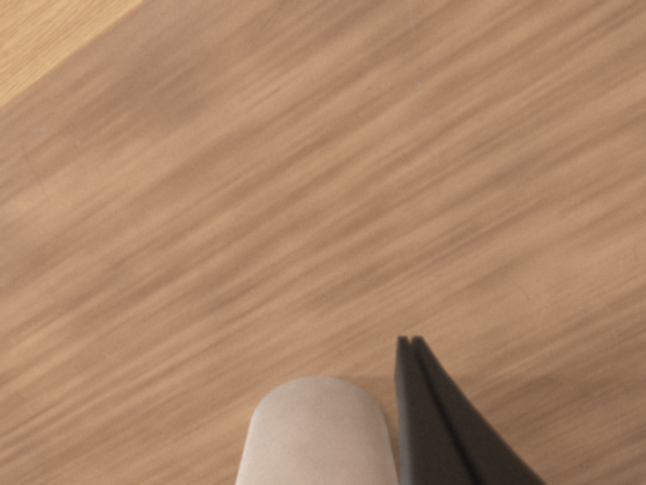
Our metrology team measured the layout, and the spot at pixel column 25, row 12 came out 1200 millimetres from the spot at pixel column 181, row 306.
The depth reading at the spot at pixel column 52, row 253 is 249 millimetres.
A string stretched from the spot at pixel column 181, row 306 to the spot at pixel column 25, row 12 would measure 1200 millimetres.
